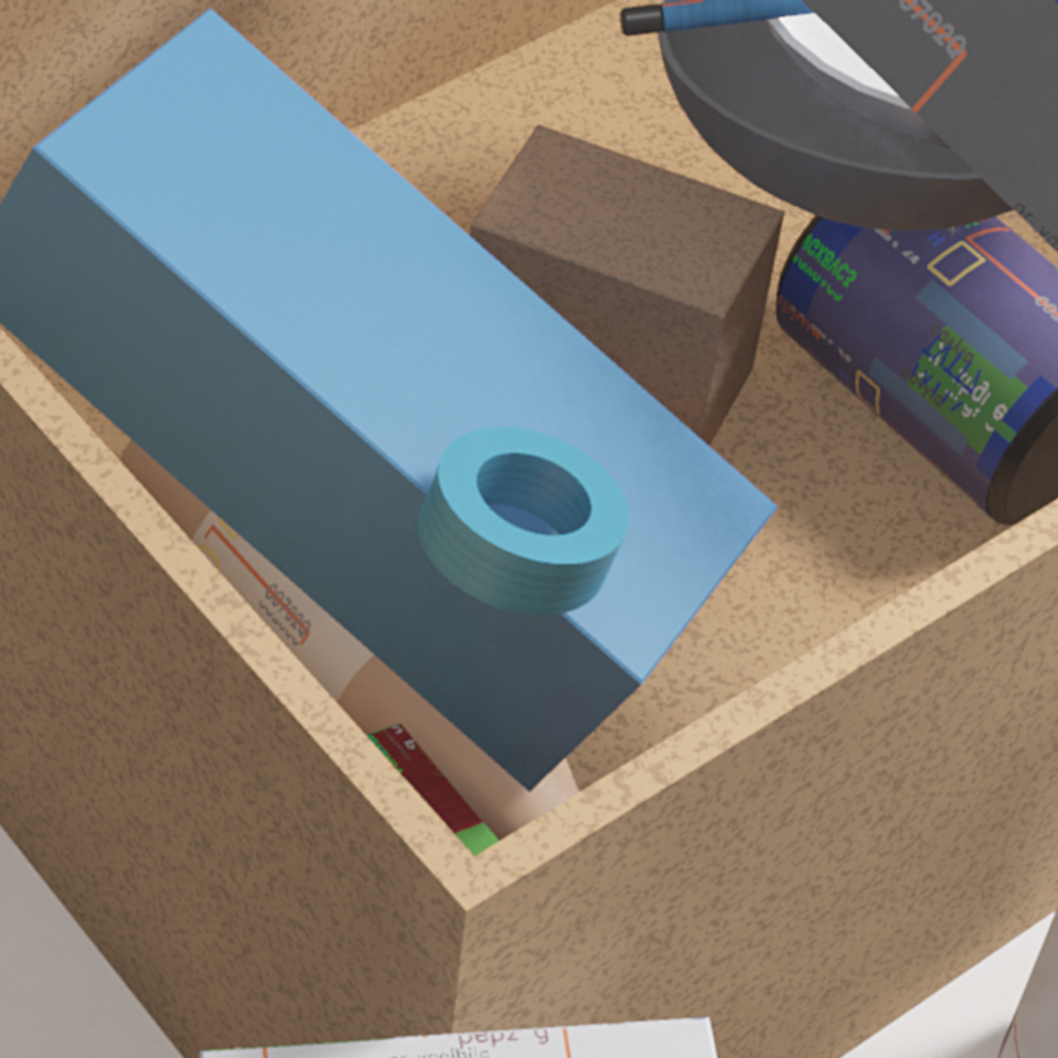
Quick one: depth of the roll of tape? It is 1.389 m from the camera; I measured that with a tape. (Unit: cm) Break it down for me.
Distance ~ 138.9 cm (given)
So the depth is 138.9 cm.
